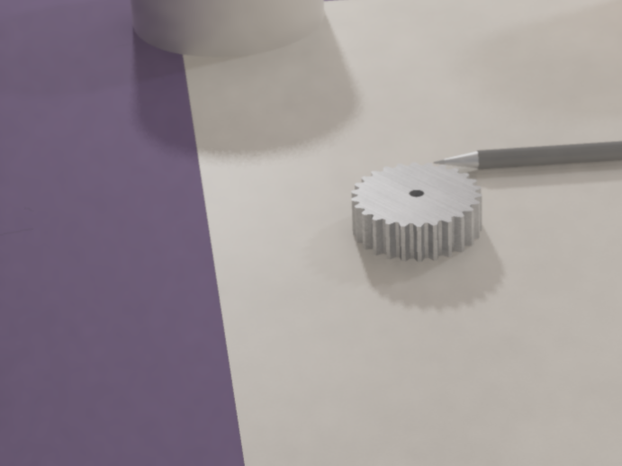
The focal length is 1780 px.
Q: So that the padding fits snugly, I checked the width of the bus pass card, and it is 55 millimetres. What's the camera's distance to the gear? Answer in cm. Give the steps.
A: Actual size ≈ 4.8 cm
Edge pixels: (352, 211), (482, 211)
Apparent size = 482 - 352 = 130 px
Distance = focal length × actual size / apparent size = 1780 × 4.8 / 130 = 65.7 cm
